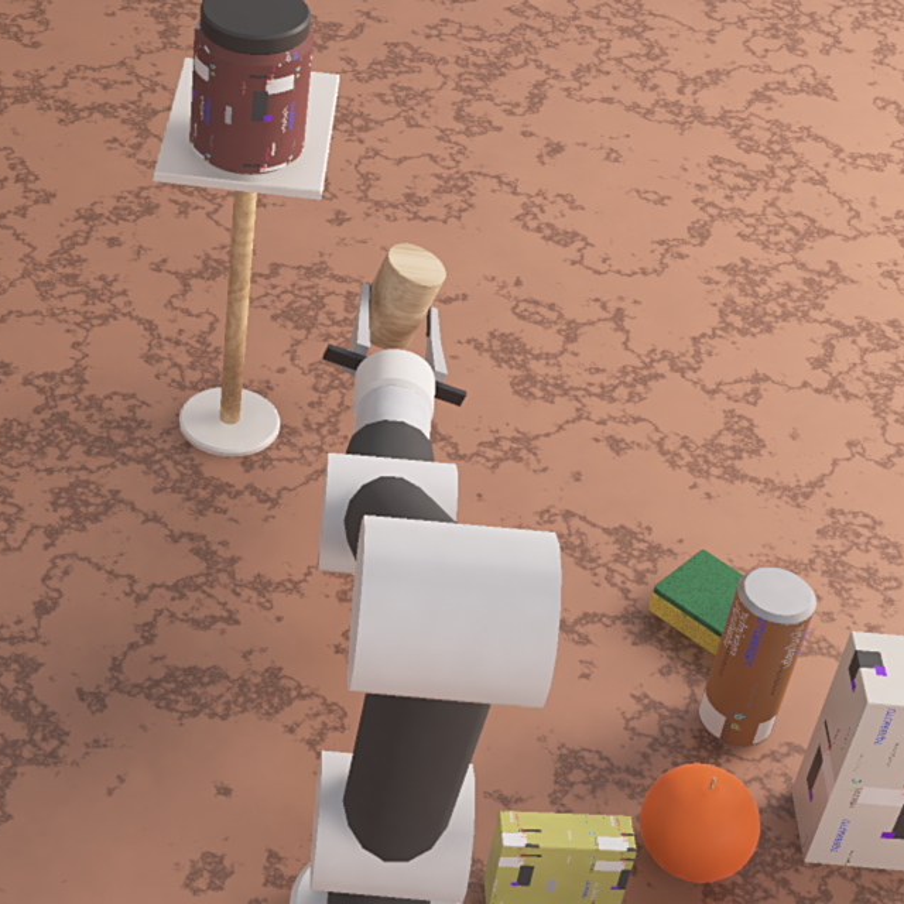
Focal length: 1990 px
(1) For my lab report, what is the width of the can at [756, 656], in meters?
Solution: My estimate is 0.05 metres.
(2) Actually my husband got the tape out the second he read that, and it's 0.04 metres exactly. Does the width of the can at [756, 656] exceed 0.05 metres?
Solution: no
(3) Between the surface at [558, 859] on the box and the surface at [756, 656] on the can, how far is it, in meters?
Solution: It comes to 0.17 metres.
